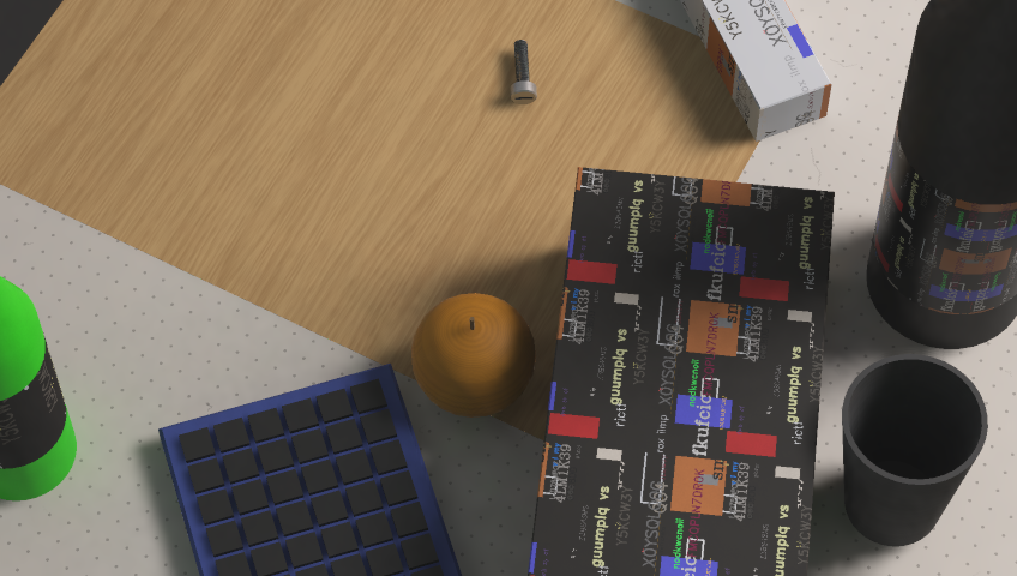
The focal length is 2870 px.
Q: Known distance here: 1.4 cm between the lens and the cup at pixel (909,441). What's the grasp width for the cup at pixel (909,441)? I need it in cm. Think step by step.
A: 1.4 cm can't be right, so I'll go by the picture.
Depth ≈ 143.4 cm
Opposite edges: (843, 450), (981, 450)
Apparent size = 981 - 843 = 138 px
Physical size = depth * apparent size / focal length = 143.4 * 138 / 2870 = 6.9 cm
